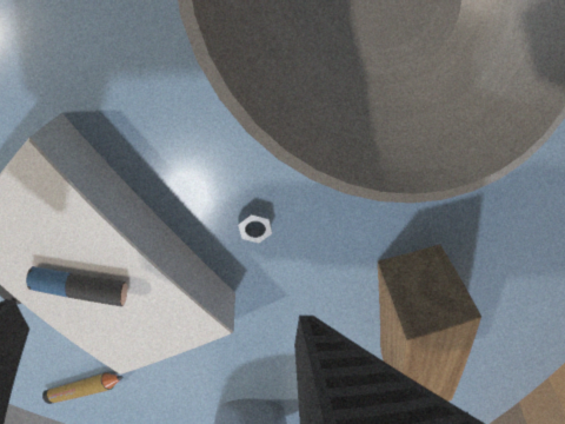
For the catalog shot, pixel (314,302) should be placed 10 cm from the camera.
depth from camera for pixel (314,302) Close to 19 cm.
